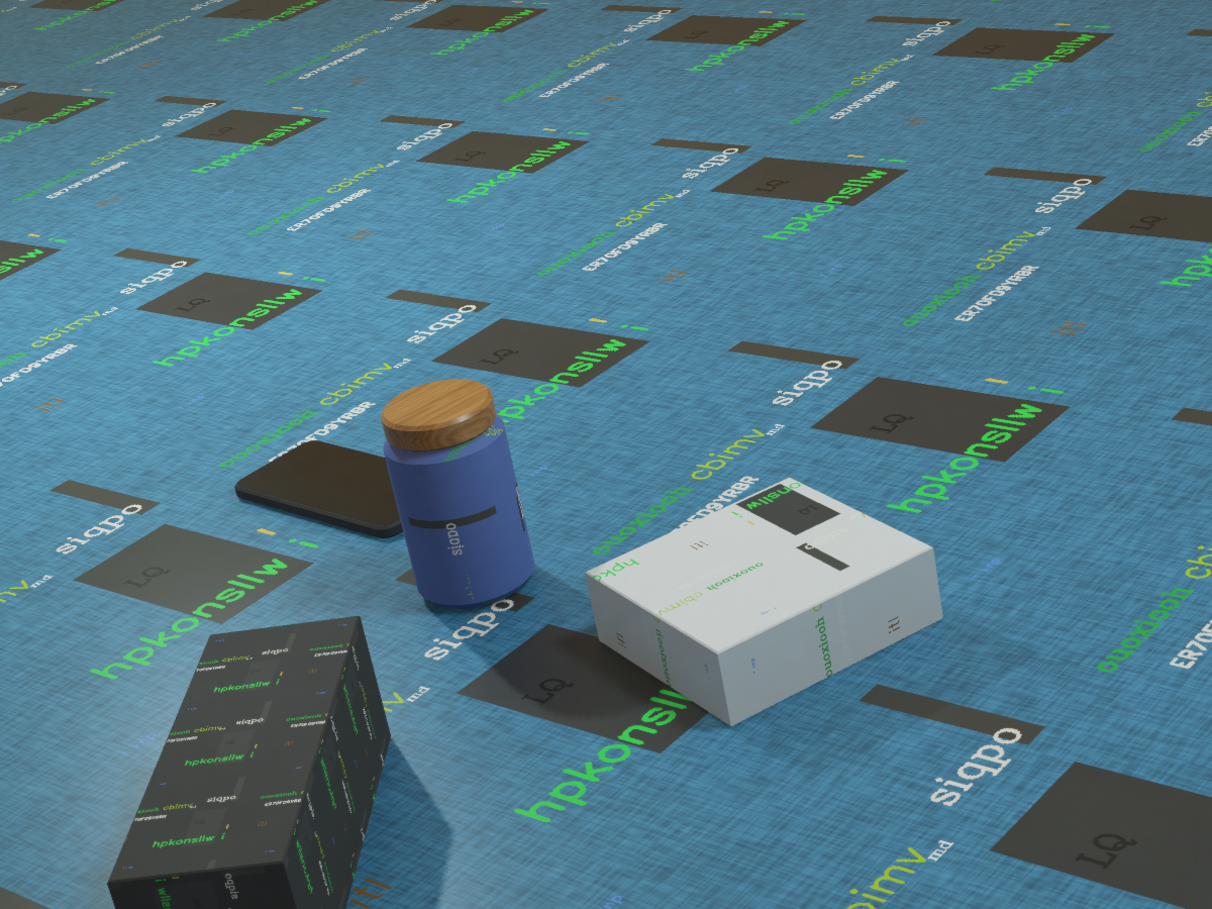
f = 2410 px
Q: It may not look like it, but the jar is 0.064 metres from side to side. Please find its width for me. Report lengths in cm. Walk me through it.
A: True span = 6.4 cm, as given
Answer: 6.4 cm
